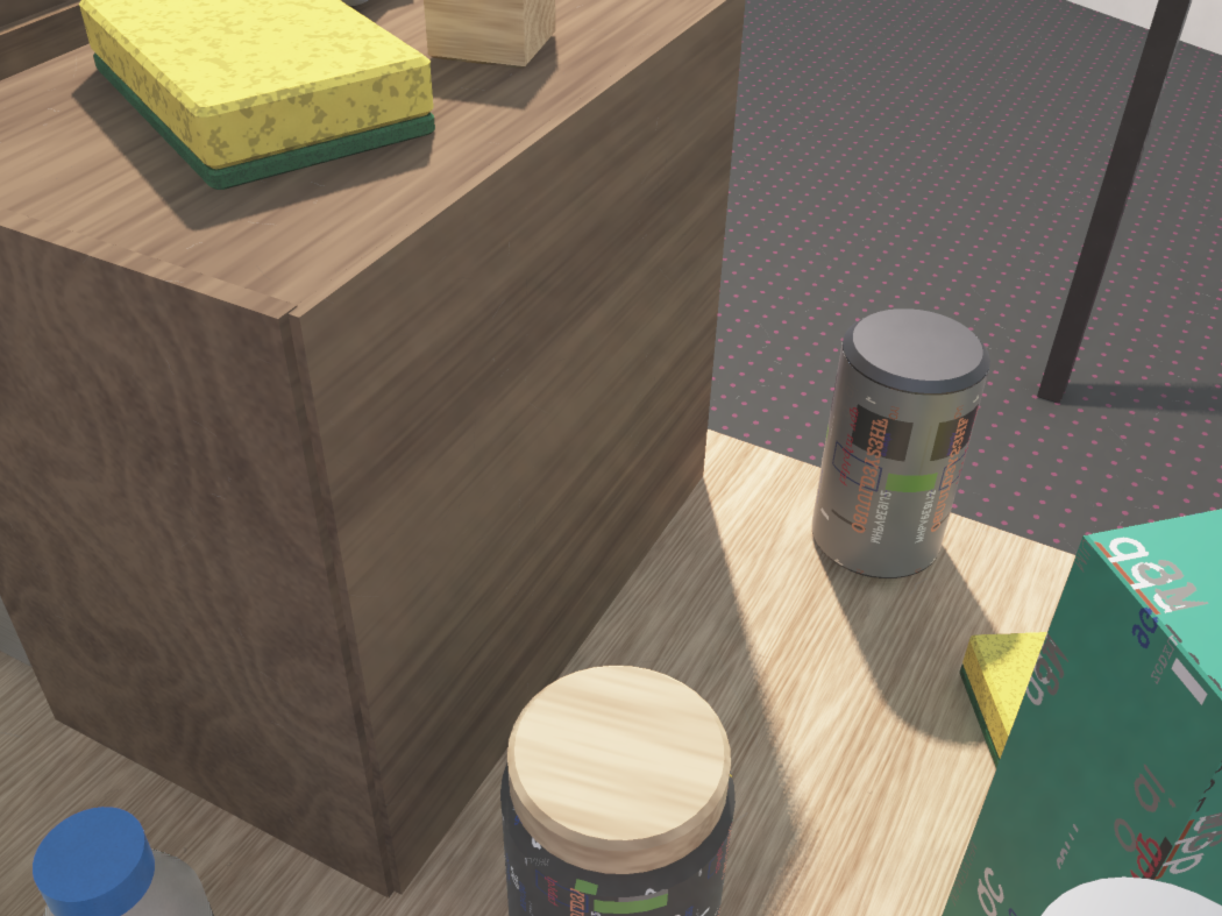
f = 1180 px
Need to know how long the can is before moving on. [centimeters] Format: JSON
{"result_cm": 13.2}
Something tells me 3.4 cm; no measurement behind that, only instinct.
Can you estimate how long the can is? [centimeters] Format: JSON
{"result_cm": 13.2}
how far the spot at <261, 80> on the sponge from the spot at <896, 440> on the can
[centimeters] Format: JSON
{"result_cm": 31.8}
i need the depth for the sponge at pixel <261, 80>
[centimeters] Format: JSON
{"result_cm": 34.1}
